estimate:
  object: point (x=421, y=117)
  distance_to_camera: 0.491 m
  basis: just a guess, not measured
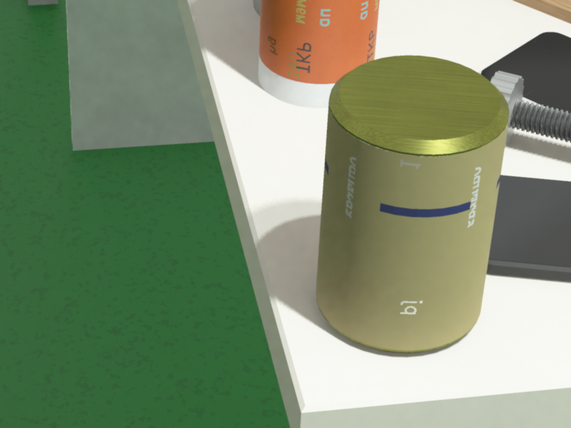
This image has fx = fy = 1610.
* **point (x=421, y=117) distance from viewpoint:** 0.643 m.
